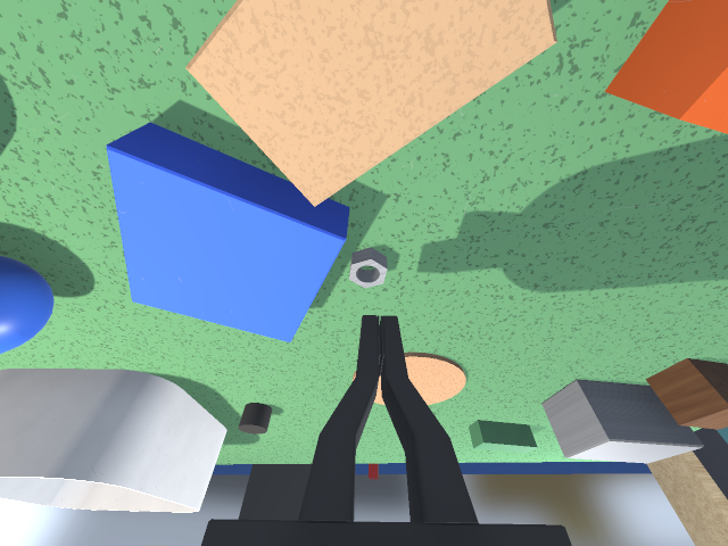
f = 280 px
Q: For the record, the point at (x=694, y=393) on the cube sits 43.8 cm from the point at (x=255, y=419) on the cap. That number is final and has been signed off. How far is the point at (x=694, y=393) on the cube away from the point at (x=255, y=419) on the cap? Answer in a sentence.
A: In the real scene, the point at (x=694, y=393) on the cube and the point at (x=255, y=419) on the cap are separated by 43.8 cm, point to point.
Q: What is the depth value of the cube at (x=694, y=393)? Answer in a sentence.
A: The camera depth at the cube at (x=694, y=393) is 24.5 cm.
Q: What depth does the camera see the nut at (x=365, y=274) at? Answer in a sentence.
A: The nut at (x=365, y=274) sits 18.3 cm from the camera.
